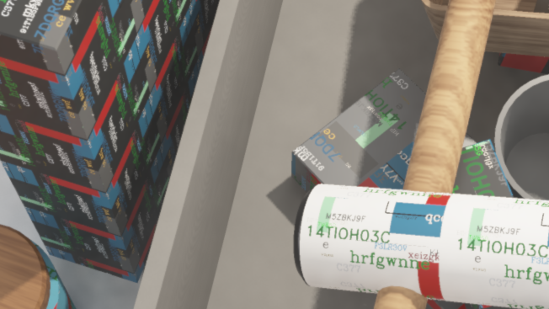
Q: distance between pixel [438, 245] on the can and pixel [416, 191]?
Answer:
approximately 3.9 cm
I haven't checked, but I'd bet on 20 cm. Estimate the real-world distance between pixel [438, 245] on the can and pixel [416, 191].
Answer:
approximately 3.9 cm
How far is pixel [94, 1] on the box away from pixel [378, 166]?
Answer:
approximately 26.5 cm
